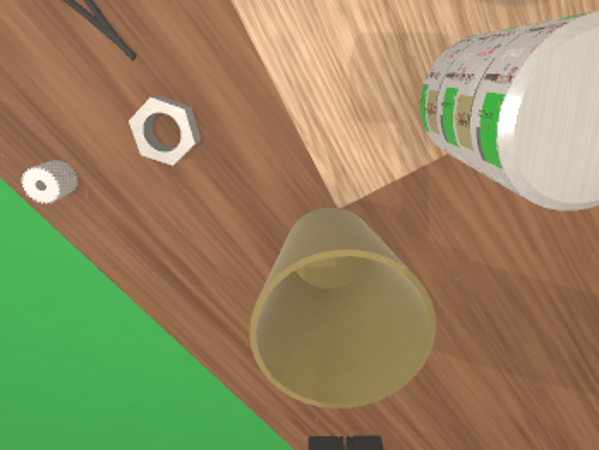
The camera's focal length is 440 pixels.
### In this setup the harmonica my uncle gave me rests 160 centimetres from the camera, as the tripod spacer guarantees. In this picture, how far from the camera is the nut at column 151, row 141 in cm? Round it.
27 centimetres

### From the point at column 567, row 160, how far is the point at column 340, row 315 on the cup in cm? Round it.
16 centimetres

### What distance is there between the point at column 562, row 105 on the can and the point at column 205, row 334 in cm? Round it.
26 centimetres

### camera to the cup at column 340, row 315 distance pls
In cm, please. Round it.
27 centimetres

